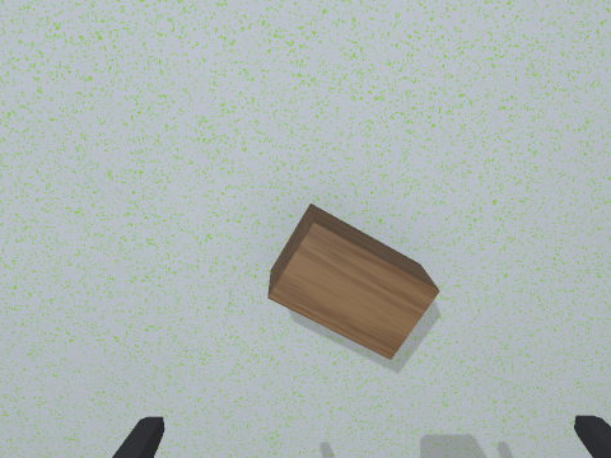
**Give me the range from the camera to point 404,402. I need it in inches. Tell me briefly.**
Depth: 11.2 inches.

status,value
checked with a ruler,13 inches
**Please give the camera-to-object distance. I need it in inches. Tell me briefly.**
13 inches from the camera.

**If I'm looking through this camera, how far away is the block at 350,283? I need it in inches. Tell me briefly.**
It's 10.1 inches away.

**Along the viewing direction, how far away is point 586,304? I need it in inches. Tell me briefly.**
The depth is 12.3 inches.

